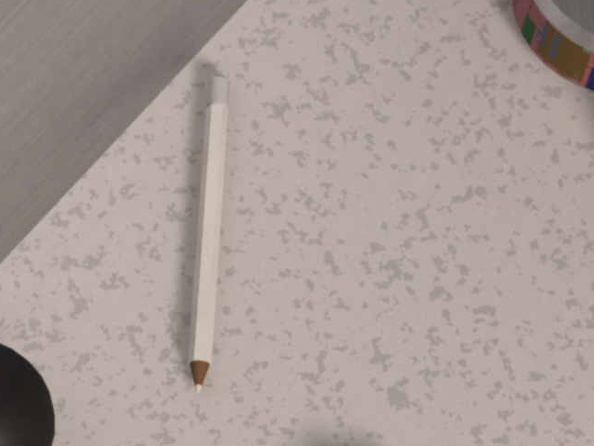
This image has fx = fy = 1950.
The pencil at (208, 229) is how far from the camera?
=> Maybe 705 mm.
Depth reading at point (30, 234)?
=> 710 mm from the camera.
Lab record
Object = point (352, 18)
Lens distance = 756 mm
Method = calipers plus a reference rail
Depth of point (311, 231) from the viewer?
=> 716 mm from the camera.
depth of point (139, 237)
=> The depth is 711 mm.
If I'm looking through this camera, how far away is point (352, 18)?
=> The depth is 756 mm.
